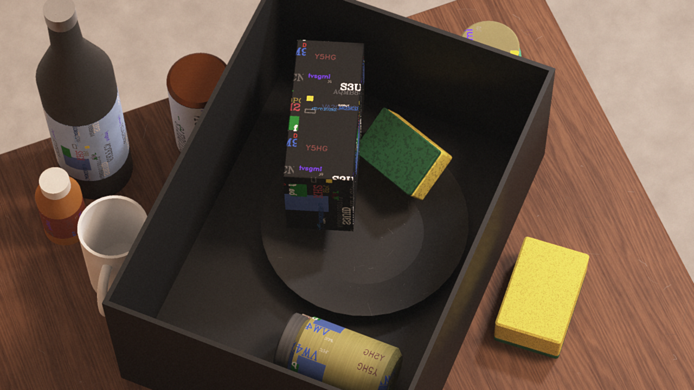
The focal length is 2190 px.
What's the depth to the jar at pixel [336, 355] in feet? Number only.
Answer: 6.9
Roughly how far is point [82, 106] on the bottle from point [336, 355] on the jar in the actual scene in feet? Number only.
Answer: 1.1
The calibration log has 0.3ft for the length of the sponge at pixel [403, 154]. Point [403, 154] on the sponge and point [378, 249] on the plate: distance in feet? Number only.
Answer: 0.3
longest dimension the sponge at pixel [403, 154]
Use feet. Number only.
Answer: 0.3
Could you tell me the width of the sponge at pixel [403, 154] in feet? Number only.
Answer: 0.2
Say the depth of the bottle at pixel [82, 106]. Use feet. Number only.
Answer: 7.1
